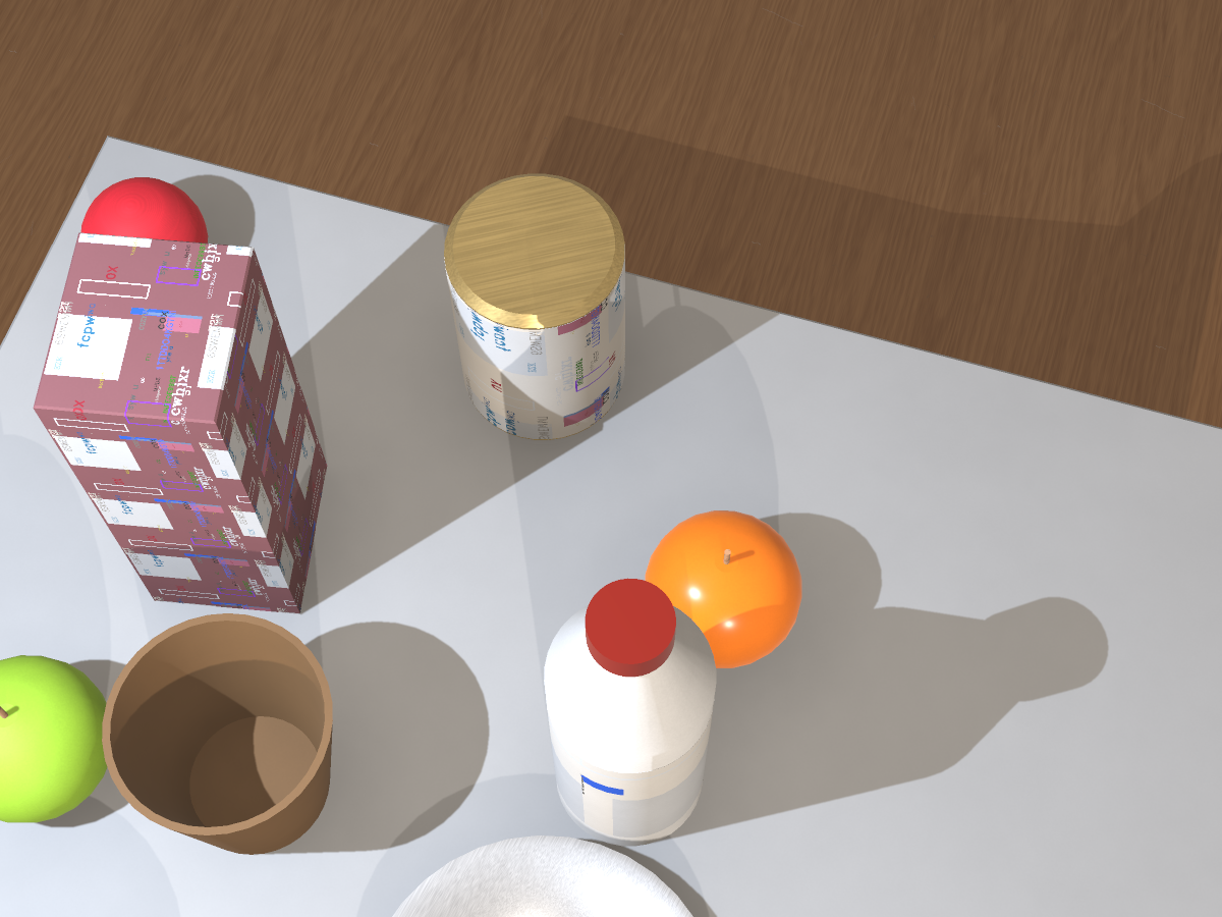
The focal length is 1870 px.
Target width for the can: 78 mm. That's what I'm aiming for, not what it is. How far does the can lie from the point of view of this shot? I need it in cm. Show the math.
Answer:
True size ~ 7.1 cm
Opposite edges: (452, 306), (624, 306)
Size in the image = 624 - 452 = 172 px
Distance from the camera = focal length * true size / size in the image = 1870 * 7.1 / 172 = 77.2 cm
